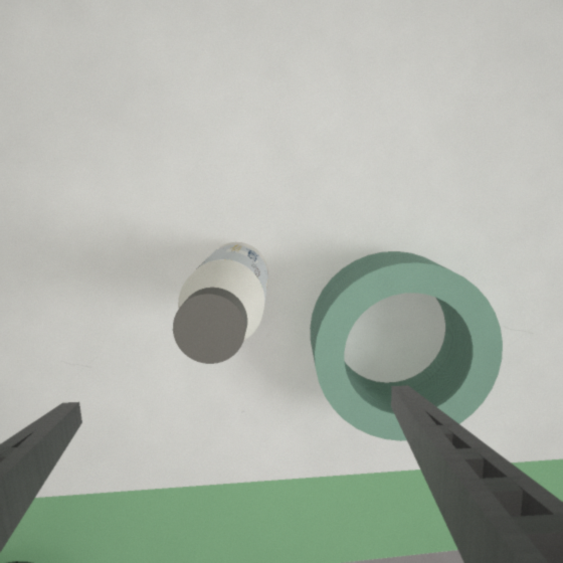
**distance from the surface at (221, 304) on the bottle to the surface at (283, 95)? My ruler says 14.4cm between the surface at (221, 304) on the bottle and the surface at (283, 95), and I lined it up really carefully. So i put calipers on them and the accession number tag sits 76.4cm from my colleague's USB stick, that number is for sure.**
14.4cm

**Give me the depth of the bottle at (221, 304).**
16.8cm

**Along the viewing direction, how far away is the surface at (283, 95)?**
25.8cm

